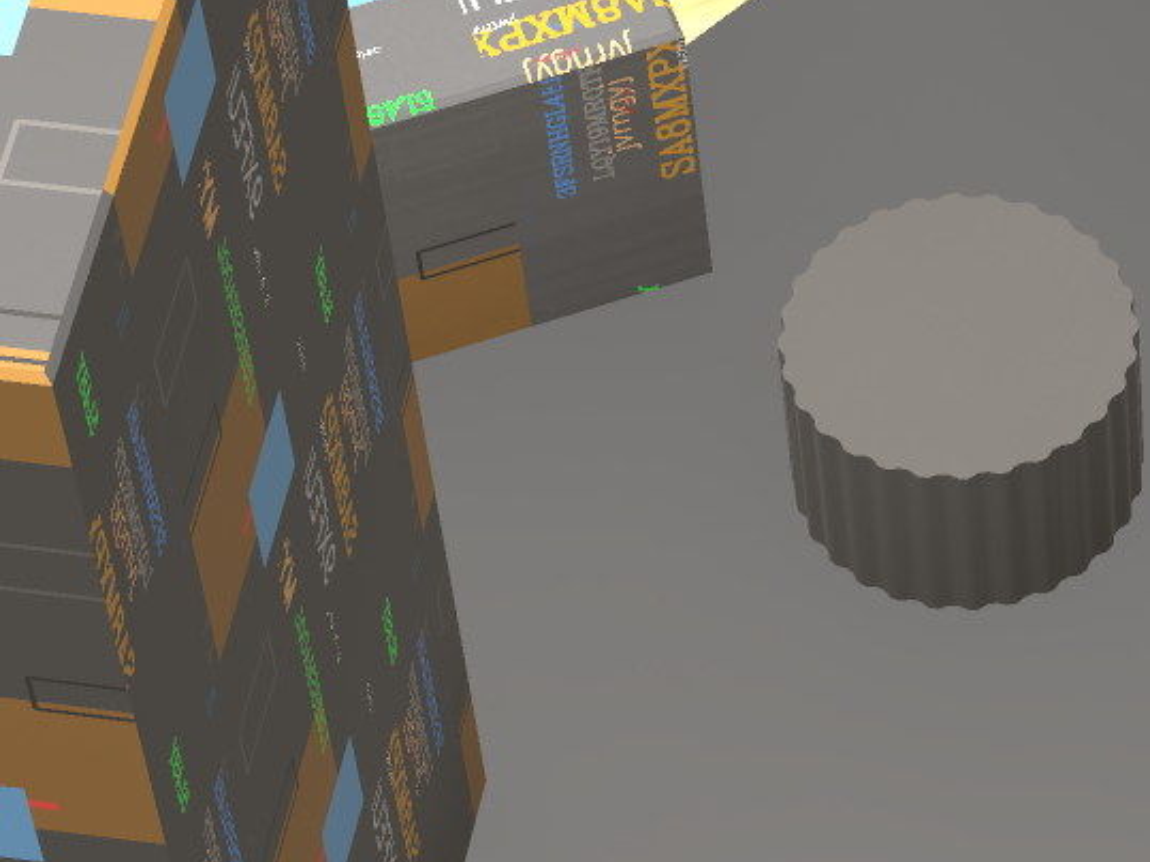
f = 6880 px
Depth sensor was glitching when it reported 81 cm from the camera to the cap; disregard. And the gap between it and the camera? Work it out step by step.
True size ~ 4.0 cm
Edges: (786, 409), (1140, 394)
Apparent size = sqrt((1140 - 786)**2 + (409 - 394)**2) = 354 px
Depth = focal length * true size / apparent size = 6880 * 4.0 / 354 = 77.7 cm
